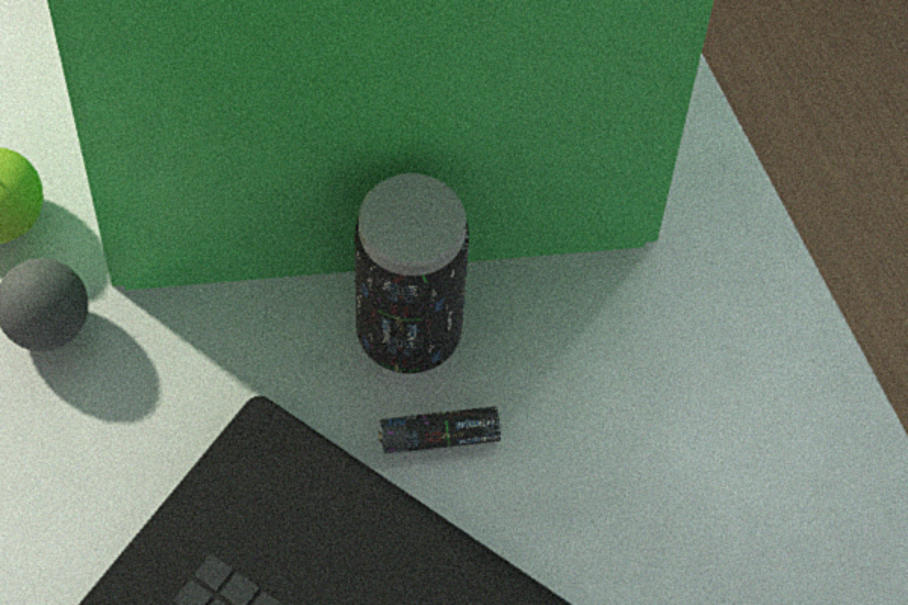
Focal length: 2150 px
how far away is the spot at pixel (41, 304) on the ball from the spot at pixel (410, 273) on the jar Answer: Approx. 232 millimetres
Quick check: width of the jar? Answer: Approx. 62 millimetres
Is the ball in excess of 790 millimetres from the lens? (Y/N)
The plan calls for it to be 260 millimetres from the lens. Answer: Y
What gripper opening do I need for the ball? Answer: Approx. 55 millimetres
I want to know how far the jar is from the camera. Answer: Approx. 1196 millimetres
